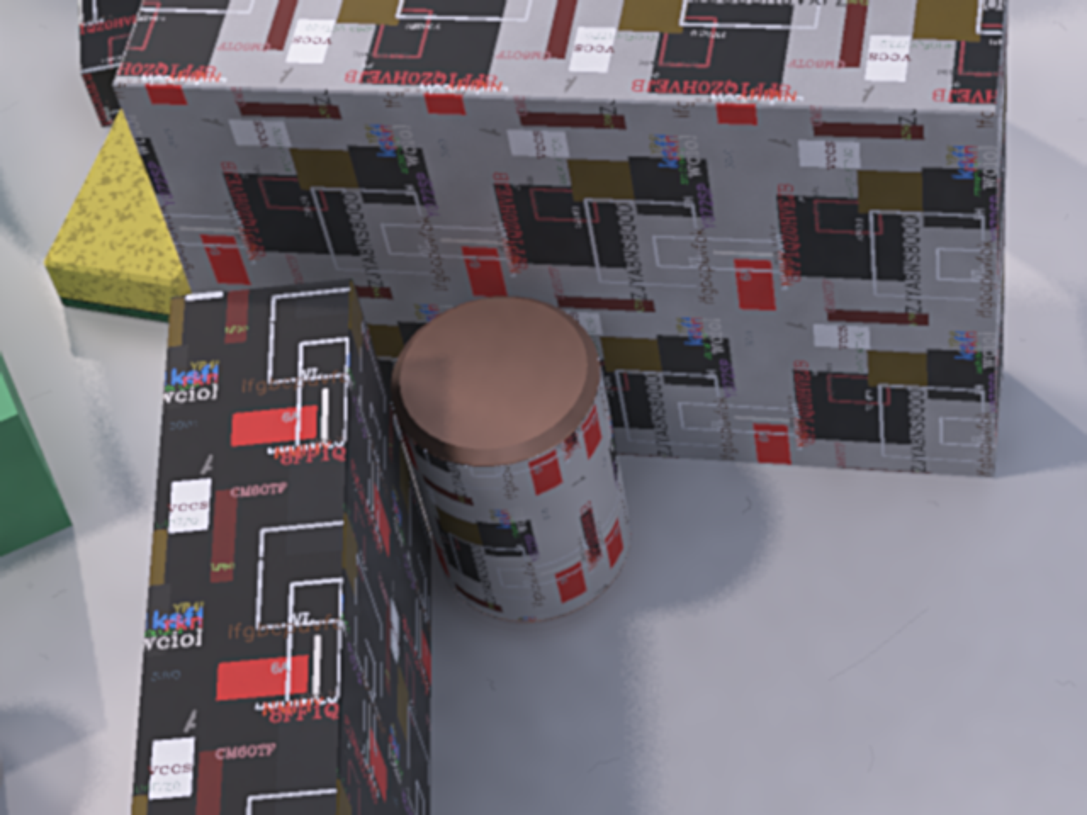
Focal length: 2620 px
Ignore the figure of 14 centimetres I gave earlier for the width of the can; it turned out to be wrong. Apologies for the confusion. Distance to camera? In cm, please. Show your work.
Physical span ≈ 7.2 cm
Endpoints: (417, 486), (612, 431)
Span in pixels = √((612 − 417)² + (486 − 431)²) = 203 px
Distance = focal length × physical span / span in pixels = 2620 × 7.2 / 203 = 92.9 cm
